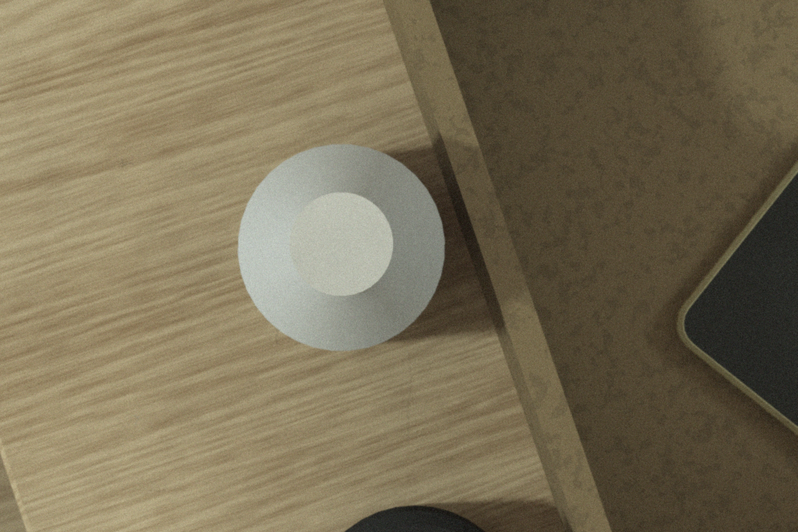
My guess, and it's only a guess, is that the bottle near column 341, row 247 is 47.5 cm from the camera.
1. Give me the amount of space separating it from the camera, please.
Looks like 81.3 cm.
